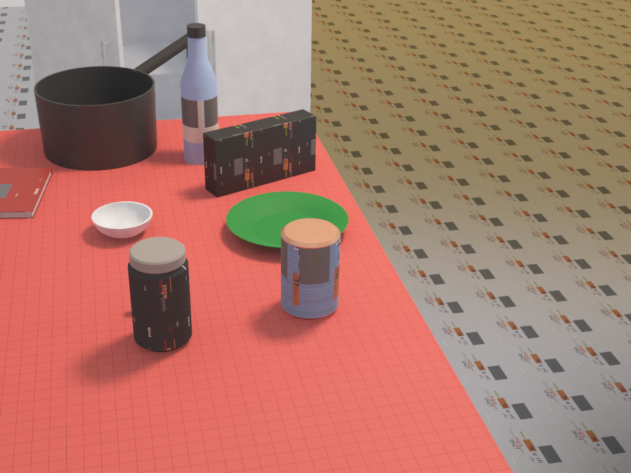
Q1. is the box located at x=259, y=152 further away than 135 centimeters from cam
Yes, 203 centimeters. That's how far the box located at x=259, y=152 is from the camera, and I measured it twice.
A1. yep

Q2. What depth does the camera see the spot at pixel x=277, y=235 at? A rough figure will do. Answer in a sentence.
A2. That's 186 centimeters.

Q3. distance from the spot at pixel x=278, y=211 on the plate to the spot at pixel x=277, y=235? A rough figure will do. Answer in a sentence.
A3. It comes to 10 centimeters.

